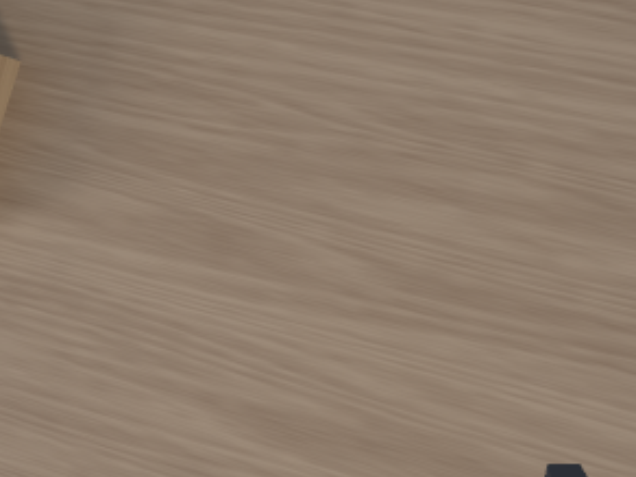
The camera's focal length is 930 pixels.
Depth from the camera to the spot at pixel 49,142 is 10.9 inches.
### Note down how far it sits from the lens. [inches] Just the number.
10.9

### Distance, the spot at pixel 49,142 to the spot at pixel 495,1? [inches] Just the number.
5.3

